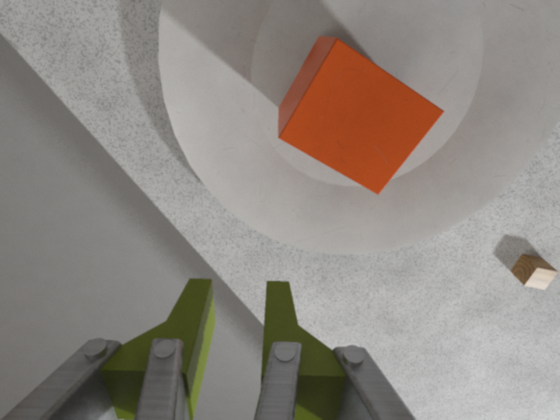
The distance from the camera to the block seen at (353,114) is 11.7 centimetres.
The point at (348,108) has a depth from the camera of 11.6 centimetres.
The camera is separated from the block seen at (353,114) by 11.7 centimetres.
